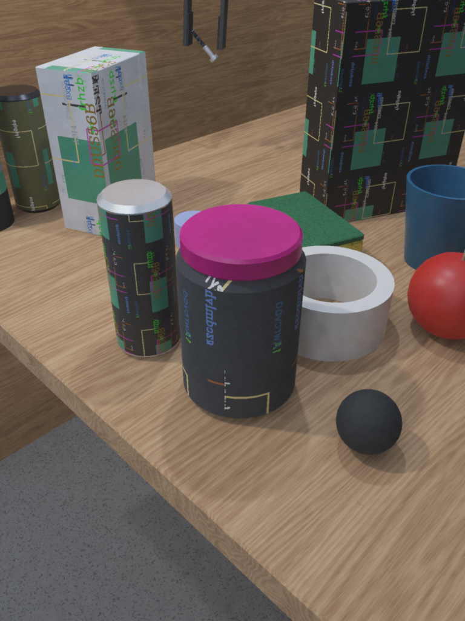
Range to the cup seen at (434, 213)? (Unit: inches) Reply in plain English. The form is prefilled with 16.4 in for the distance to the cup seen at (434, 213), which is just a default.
It's roughly 20.6 in from the lens.
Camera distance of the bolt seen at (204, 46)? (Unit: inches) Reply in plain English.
Around 28.1 in.
